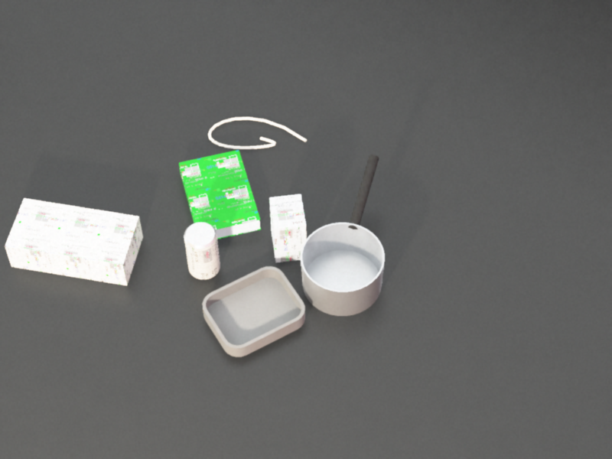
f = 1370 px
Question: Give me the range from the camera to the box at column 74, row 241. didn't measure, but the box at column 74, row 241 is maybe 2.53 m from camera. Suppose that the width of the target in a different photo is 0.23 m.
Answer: I'd say 2.82 m.

